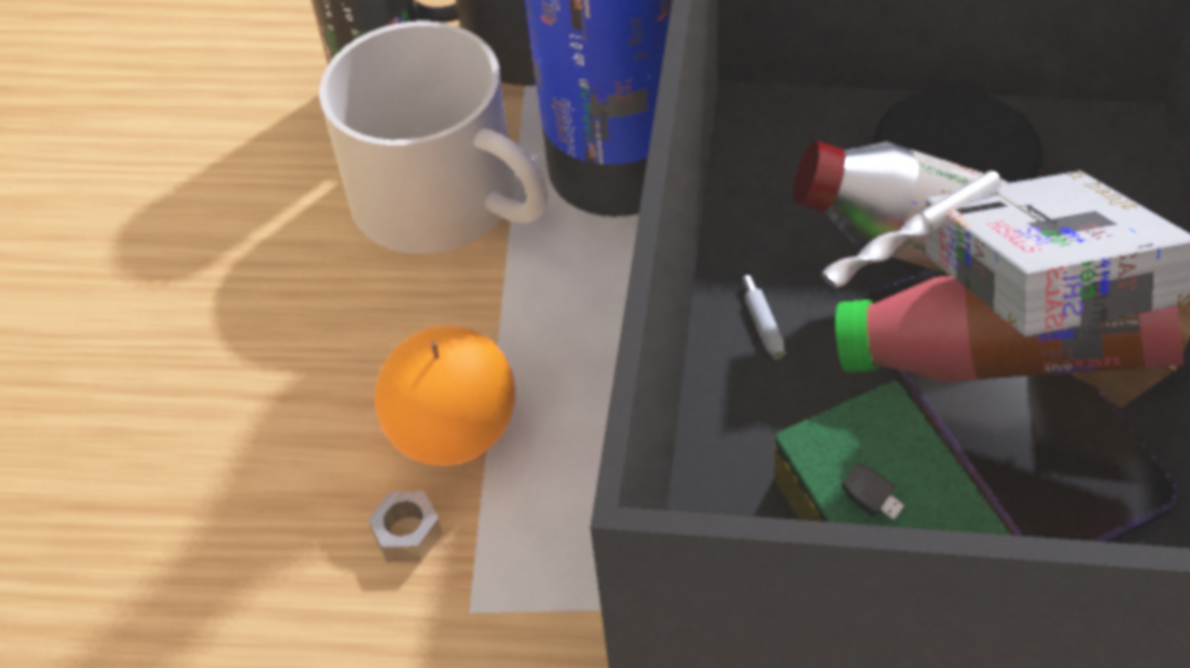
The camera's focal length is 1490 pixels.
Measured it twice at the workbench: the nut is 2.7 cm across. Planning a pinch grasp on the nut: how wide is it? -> 2.7 cm
